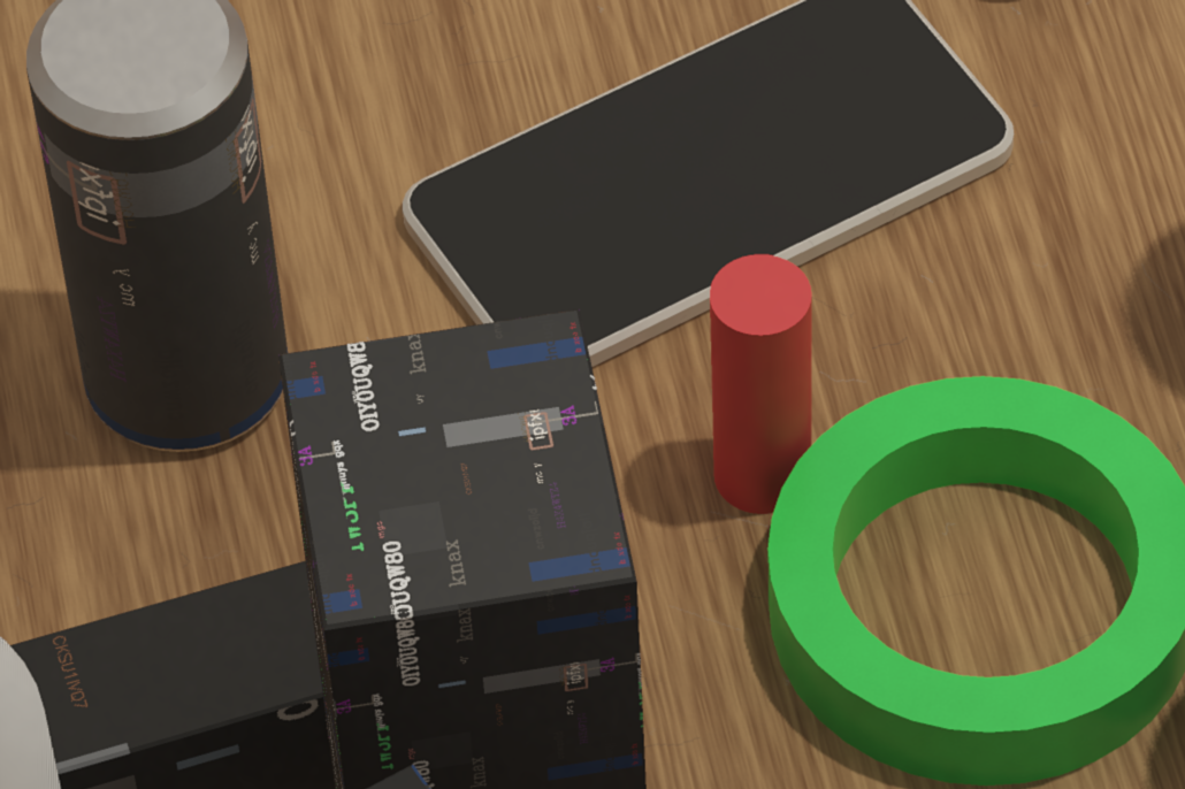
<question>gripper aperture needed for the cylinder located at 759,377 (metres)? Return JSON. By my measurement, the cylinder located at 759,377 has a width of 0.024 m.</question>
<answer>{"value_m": 0.024}</answer>
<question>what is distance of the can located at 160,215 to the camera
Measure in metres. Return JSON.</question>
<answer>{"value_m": 1.284}</answer>
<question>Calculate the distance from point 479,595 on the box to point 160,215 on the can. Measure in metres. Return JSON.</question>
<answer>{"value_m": 0.228}</answer>
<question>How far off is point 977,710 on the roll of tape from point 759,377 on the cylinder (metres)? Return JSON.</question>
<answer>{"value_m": 0.097}</answer>
